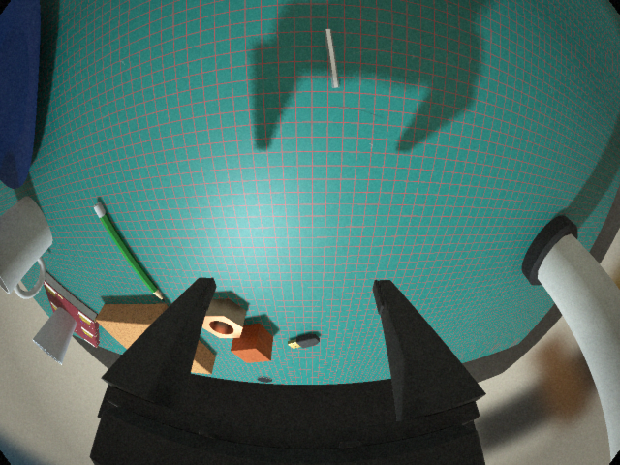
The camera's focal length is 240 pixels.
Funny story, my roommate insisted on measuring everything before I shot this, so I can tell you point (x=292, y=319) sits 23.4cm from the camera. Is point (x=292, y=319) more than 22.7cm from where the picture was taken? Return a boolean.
True
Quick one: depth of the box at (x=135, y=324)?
20.5cm
